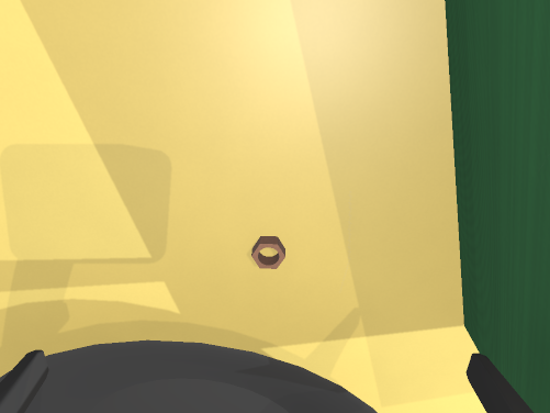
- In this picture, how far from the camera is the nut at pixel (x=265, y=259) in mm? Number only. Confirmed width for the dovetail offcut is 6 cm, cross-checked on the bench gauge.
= 135
